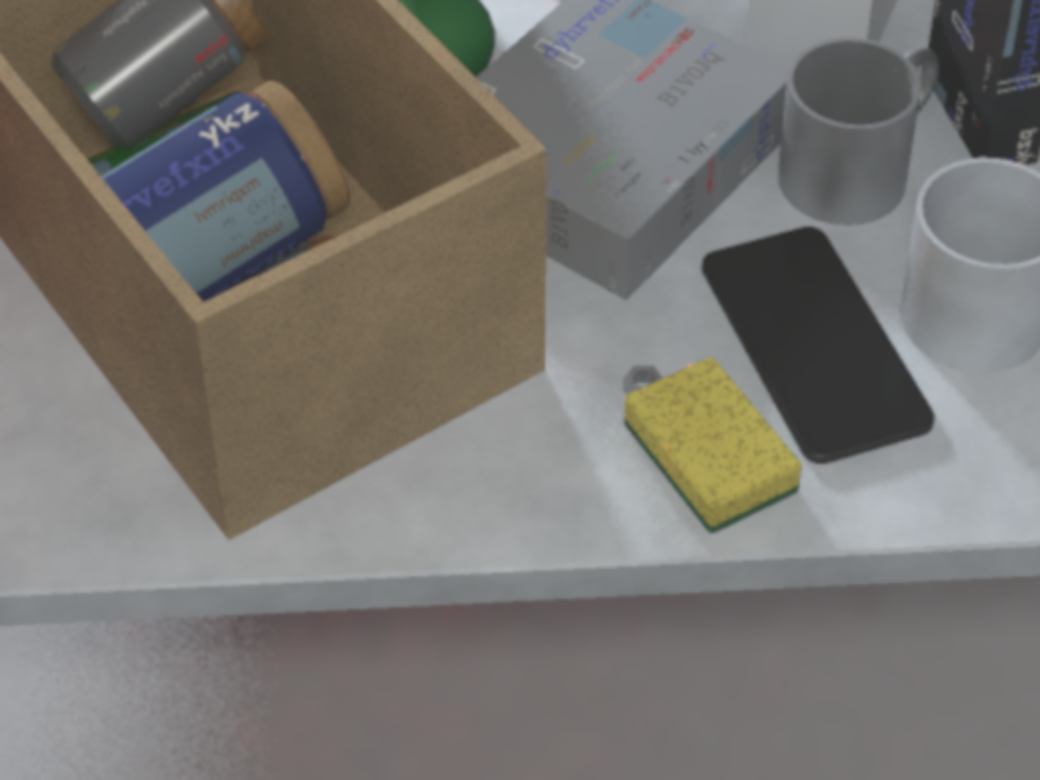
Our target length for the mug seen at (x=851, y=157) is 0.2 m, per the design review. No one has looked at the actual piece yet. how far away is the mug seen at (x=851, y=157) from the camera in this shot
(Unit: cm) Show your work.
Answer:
True size ≈ 10.8 cm
Edges: (842, 225), (868, 40)
Apparent size = √((868 − 842)² + (225 − 40)²) = 187 px
Focal length ≈ 2480 px
Distance = focal length × true size / apparent size = 2480 × 10.8 / 187 = 143.2 cm
